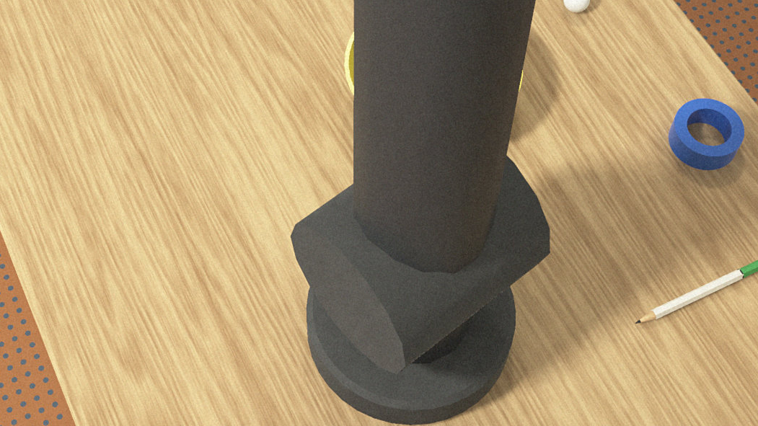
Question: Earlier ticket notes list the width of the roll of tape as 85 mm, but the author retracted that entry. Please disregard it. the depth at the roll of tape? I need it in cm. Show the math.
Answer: Real size: about 4.9 cm
Endpoints: (674, 118), (737, 150)
Size in the image = sqrt((737 - 674)^2 + (150 - 118)^2) = 71 px
Focal length: about 1260 px
Distance from the camera = focal length * real size / size in the image = 1260 * 4.9 / 71 = 87.0 cm
